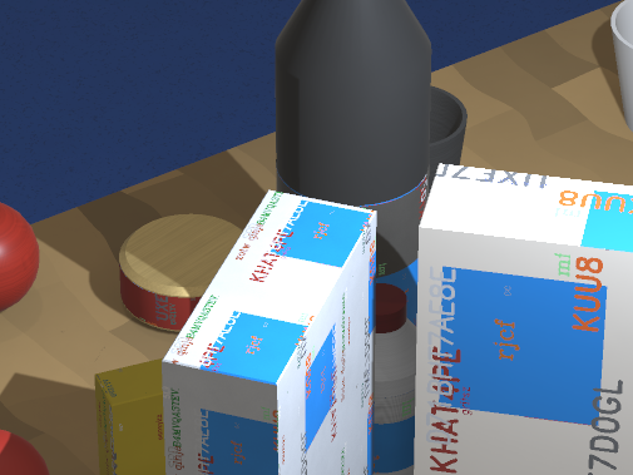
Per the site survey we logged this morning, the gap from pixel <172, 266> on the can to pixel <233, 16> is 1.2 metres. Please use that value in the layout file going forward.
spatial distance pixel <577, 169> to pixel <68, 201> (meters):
0.91
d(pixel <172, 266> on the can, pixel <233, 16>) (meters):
1.2
